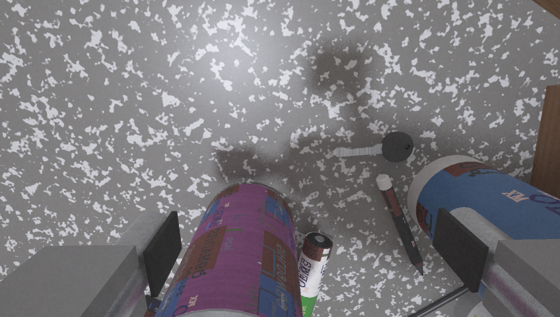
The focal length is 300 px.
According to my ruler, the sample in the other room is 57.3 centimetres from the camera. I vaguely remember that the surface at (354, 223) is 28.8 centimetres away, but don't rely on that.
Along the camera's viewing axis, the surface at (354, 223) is 22.6 centimetres out.
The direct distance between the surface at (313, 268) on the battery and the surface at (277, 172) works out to 7.3 centimetres.
